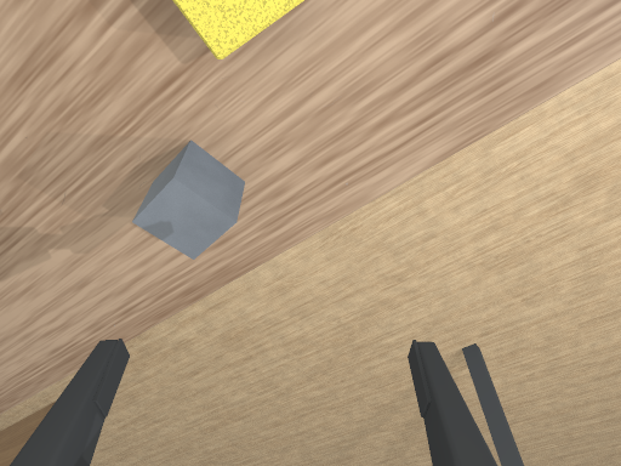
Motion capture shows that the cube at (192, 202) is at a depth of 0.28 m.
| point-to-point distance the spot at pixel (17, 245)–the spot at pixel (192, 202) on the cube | 0.22 m |
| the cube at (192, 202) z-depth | 0.28 m |
